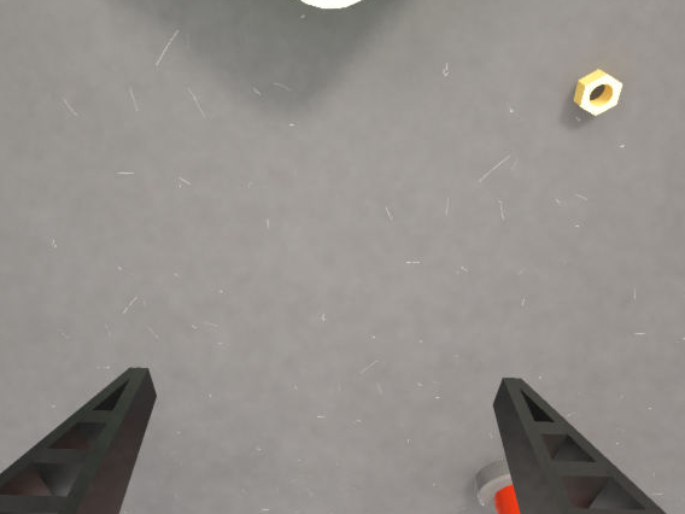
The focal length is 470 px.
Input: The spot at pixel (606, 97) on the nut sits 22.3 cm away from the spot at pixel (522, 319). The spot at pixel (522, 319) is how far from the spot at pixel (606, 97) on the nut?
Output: 22.3 cm.
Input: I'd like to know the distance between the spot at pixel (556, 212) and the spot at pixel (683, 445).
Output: About 43 cm.
